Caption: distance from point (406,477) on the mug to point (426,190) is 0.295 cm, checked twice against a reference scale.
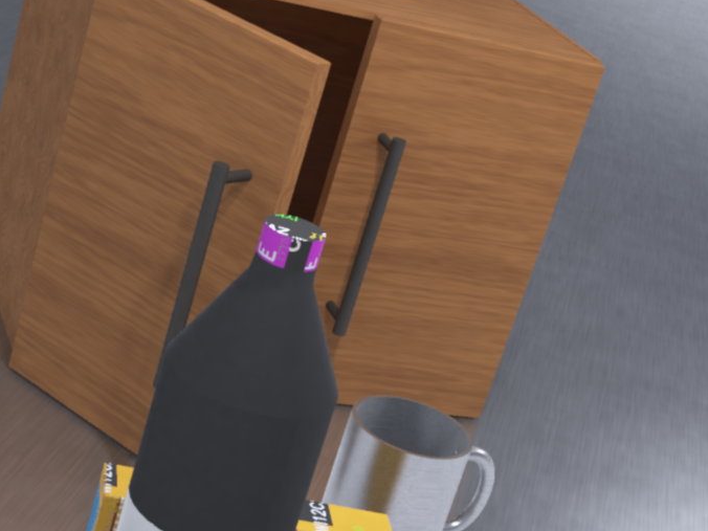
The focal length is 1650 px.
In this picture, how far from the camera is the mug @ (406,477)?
1.075 m

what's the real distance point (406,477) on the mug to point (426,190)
Roughly 0.295 m. The 0.295 cm figure must have the wrong number or unit.

